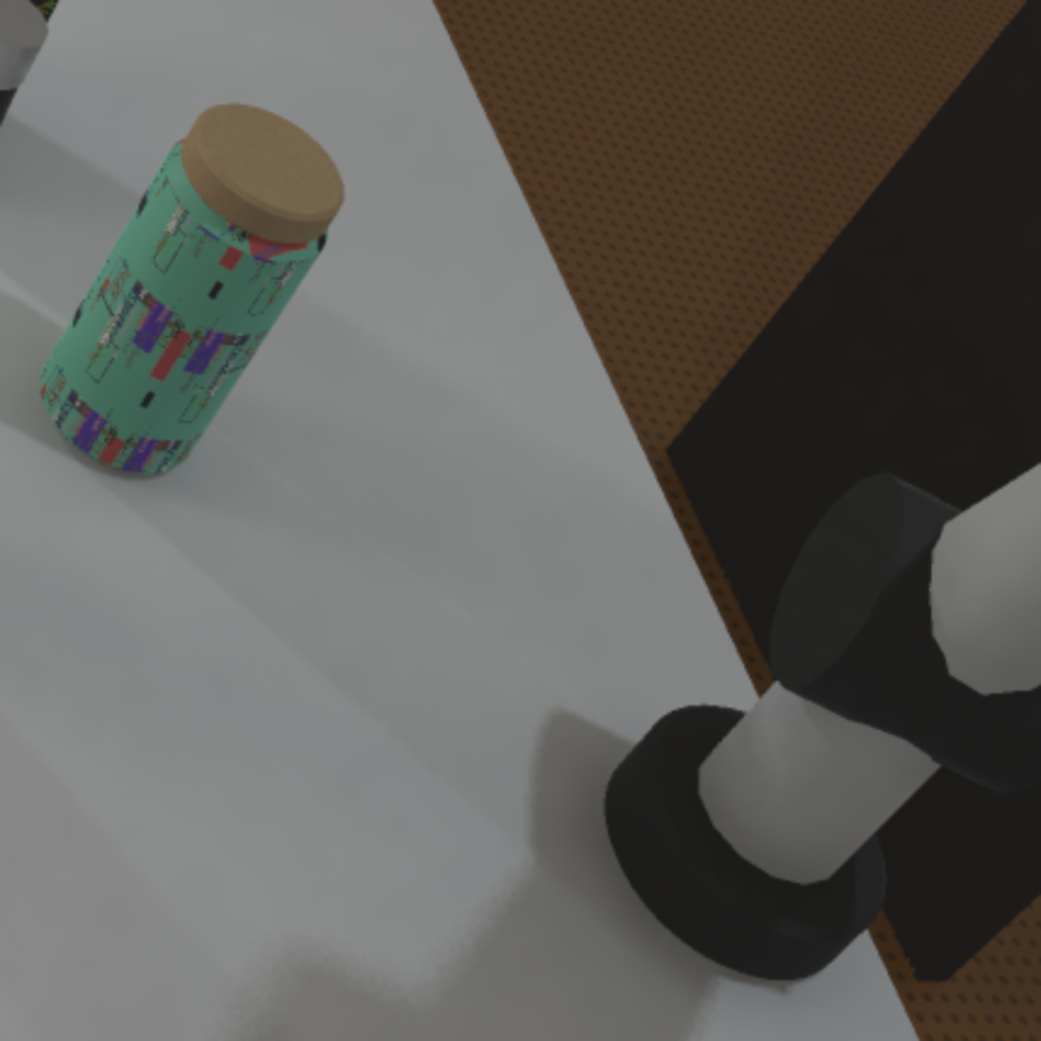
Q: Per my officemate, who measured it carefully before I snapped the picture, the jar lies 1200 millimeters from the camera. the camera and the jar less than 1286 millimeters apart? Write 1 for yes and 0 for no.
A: 1
